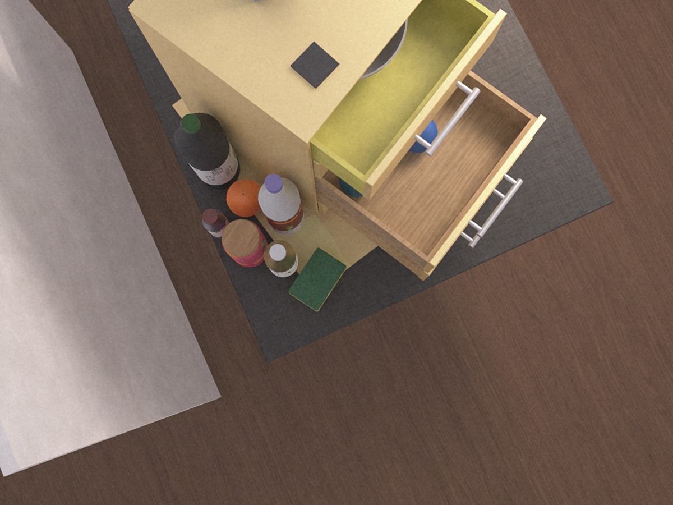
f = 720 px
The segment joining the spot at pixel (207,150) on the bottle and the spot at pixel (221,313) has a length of 121 cm.
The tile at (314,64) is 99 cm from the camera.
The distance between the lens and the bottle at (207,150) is 125 cm.
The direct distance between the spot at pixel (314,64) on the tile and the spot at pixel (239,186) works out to 48 cm.
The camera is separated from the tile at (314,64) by 99 cm.
